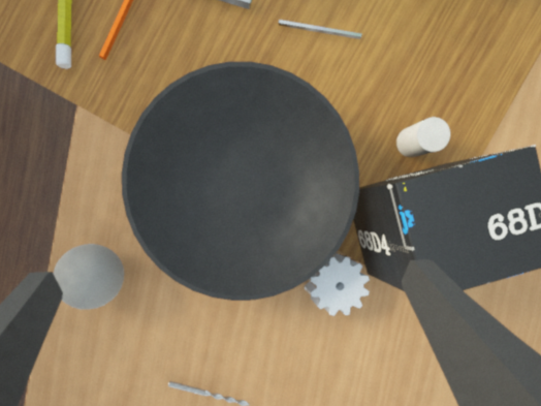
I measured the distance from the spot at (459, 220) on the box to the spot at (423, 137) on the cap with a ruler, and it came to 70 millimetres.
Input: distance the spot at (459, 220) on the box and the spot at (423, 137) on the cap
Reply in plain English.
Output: I'll go with the given 70 millimetres.
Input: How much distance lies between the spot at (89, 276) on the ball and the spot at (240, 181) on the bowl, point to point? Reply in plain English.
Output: 115 millimetres
